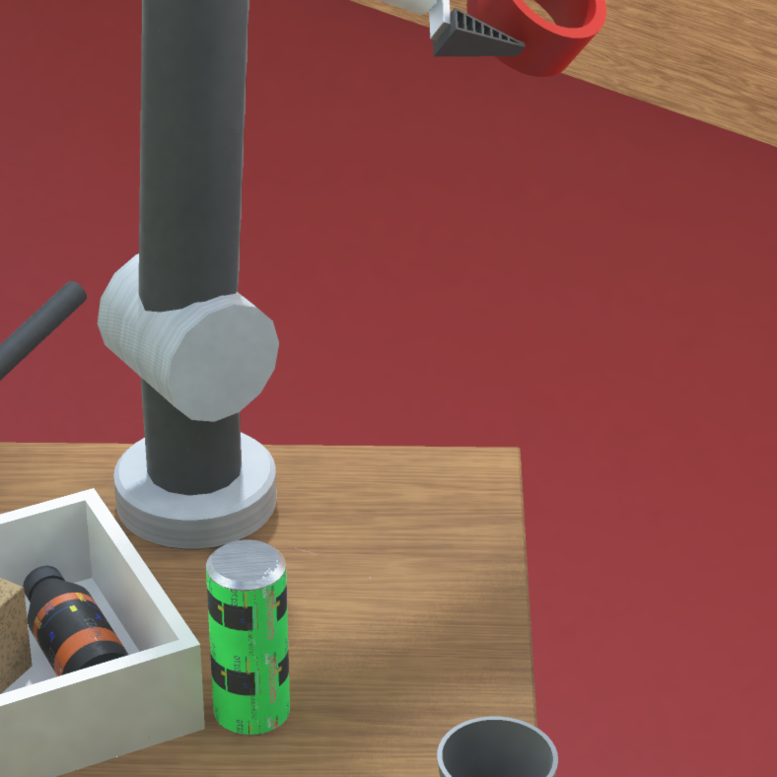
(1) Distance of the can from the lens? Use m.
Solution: 1.55
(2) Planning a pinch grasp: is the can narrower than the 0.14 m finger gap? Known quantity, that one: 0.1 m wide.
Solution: yes
